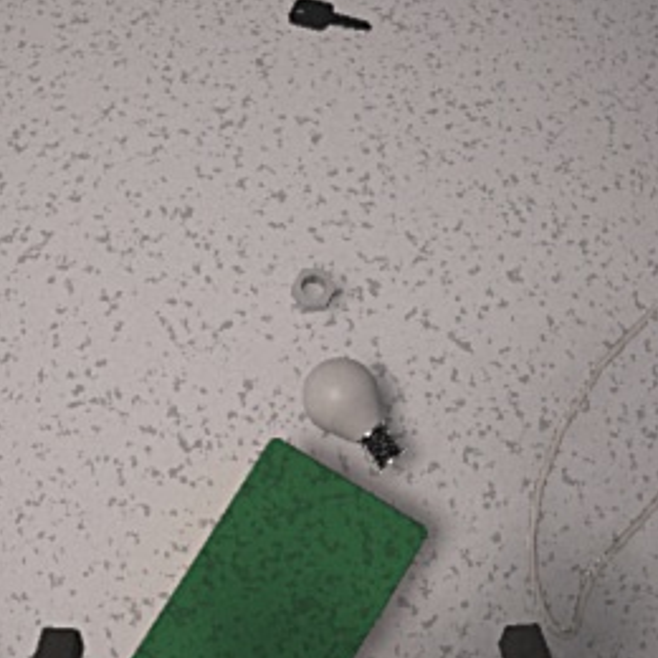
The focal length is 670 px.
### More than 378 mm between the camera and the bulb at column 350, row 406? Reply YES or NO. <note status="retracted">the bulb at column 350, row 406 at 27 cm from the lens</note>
NO.

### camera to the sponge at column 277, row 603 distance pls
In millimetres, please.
Somewhere near 210 mm.

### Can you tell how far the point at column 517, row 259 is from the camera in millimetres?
The point at column 517, row 259 sits about 295 mm away.

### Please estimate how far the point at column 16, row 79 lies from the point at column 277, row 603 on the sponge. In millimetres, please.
Straight line: 288 mm.

